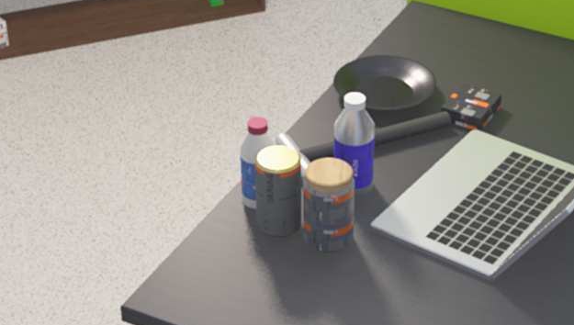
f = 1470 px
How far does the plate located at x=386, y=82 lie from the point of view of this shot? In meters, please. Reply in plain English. Roughly 2.47 m from the viewpoint.
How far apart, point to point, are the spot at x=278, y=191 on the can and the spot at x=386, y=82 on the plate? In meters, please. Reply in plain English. My estimate is 0.46 m.
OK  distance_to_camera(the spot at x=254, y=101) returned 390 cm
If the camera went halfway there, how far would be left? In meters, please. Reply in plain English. That would be 1.95 m.
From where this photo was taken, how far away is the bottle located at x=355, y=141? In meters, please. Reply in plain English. Depth: 2.16 m.
